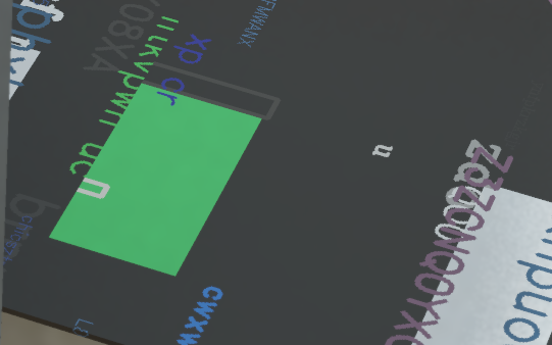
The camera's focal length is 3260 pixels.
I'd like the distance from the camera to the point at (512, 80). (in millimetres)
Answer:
485 millimetres
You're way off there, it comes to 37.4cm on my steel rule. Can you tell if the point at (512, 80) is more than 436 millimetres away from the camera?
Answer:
no
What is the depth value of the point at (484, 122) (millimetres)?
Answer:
368 millimetres
